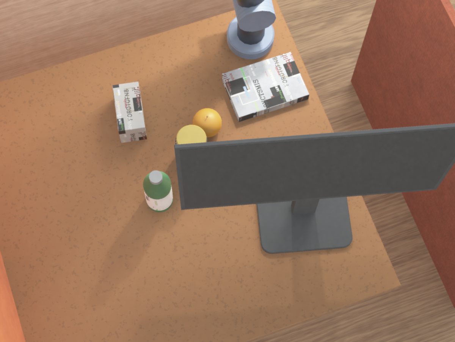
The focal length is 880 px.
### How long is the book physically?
19 cm

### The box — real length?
14 cm

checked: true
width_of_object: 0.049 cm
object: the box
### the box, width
Roughly 6 cm. The 0.049 cm figure must have the wrong number or unit.

